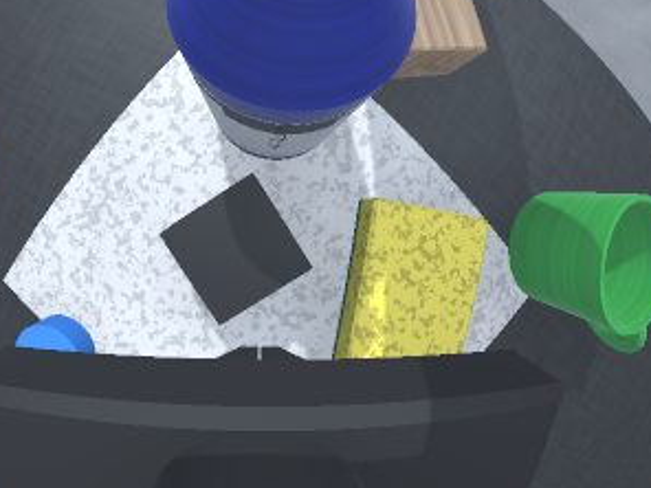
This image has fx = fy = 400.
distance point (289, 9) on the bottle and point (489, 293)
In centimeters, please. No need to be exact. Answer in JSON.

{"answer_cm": 21}

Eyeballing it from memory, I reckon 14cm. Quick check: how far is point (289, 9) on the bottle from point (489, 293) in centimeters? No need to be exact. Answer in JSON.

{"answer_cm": 21}

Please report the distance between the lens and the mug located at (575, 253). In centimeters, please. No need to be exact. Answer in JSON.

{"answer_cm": 18}

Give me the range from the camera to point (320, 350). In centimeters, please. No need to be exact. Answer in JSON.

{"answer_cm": 22}

